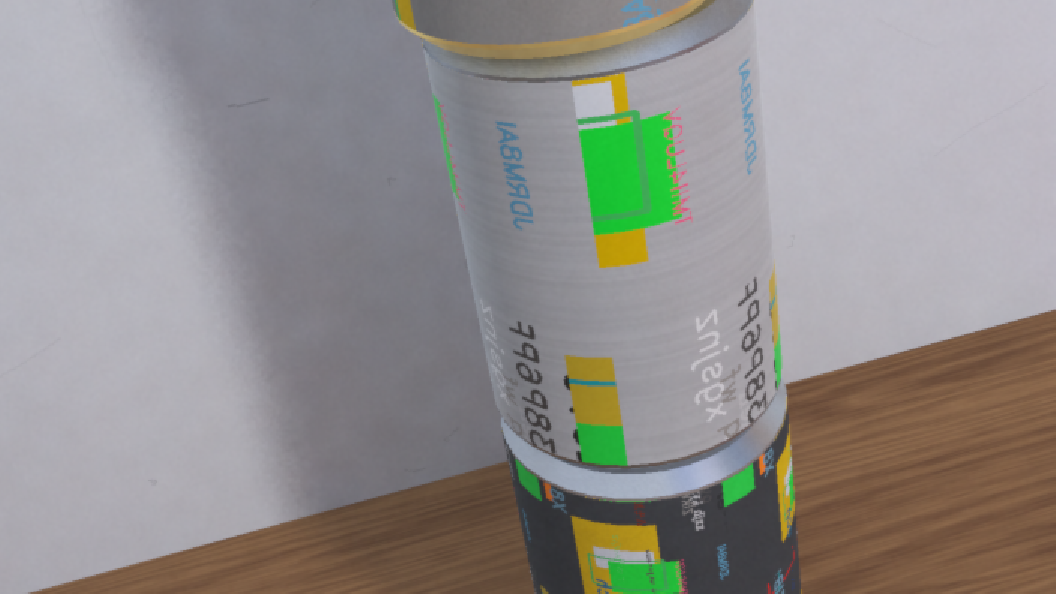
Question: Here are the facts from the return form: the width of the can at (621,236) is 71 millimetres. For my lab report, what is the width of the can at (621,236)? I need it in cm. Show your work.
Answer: True span ≈ 7.1 cm (as stated)
No estimate is needed, so the answer is 7.1 cm.
